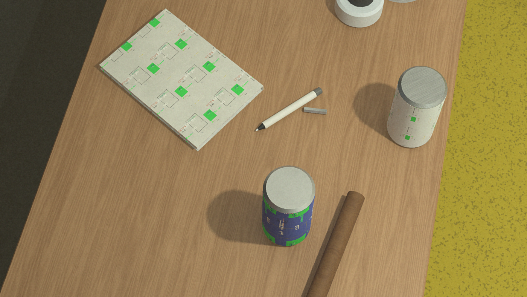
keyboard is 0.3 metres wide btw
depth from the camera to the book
Depth: 1.3 metres.
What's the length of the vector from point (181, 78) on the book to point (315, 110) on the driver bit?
approx 0.2 metres
